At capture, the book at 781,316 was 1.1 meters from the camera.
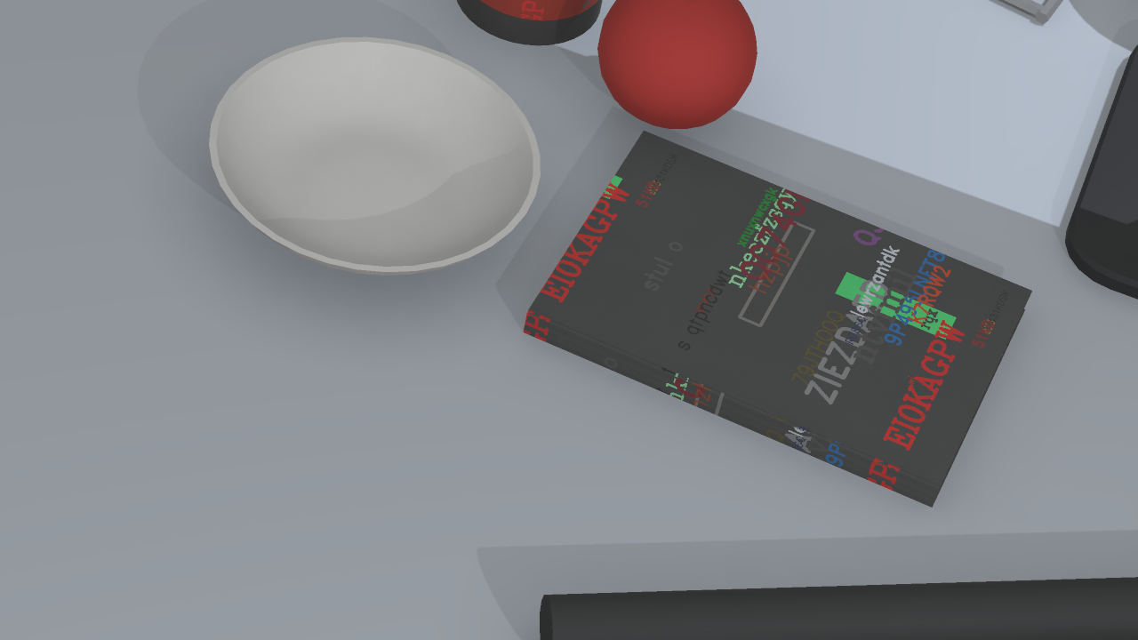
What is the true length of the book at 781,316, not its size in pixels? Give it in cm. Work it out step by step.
Distance from the camera ≈ 110.0 cm, as given
Endpoints: (582, 227), (982, 399)
Apparent span = √((982 - 582)² + (399 - 227)²) = 435 px
Focal length ≈ 3020 px
True span = distance from the camera · apparent span / focal length = 110.0 · 435 / 3020 = 15.8 cm
